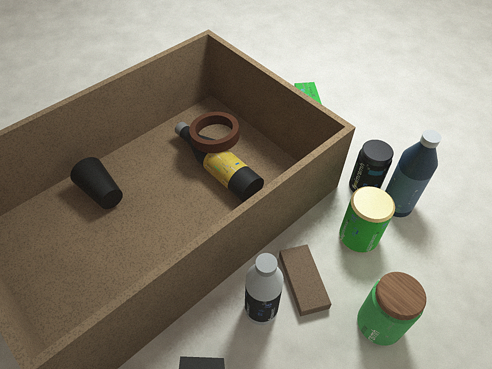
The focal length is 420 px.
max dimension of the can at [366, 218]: 0.123 m
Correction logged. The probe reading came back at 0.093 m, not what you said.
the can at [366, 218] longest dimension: 0.093 m
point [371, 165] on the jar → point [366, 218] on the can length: 0.097 m
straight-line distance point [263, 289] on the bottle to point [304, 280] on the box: 0.11 m
